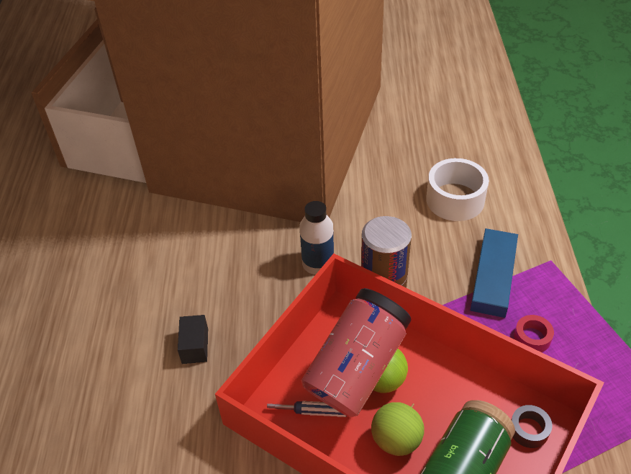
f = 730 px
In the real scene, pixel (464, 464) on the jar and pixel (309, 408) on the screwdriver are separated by 209 millimetres, point to point.
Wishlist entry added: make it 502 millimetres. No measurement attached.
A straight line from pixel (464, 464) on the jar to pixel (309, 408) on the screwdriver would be 209 millimetres long.
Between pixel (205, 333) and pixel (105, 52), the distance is 577 millimetres.
